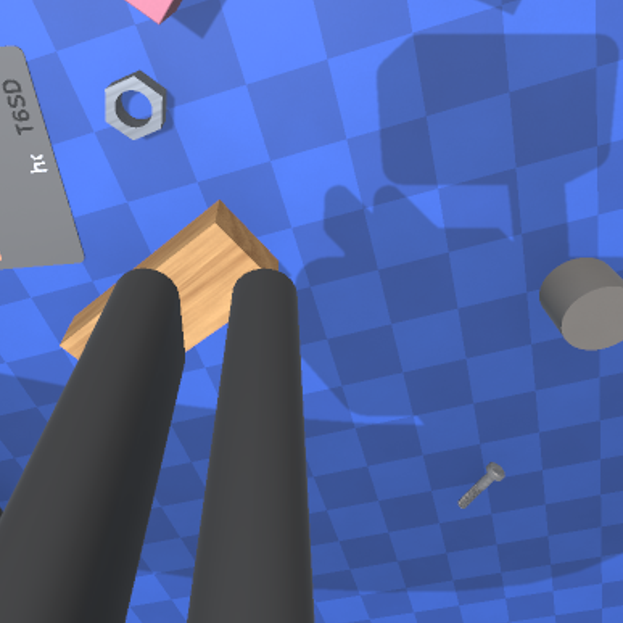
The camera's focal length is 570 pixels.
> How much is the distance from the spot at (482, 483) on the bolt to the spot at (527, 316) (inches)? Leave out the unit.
4.1
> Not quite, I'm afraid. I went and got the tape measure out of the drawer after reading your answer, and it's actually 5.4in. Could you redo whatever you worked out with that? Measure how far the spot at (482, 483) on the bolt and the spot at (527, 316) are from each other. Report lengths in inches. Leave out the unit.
5.4
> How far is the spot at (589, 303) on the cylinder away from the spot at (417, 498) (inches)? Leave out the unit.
8
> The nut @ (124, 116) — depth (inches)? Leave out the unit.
10
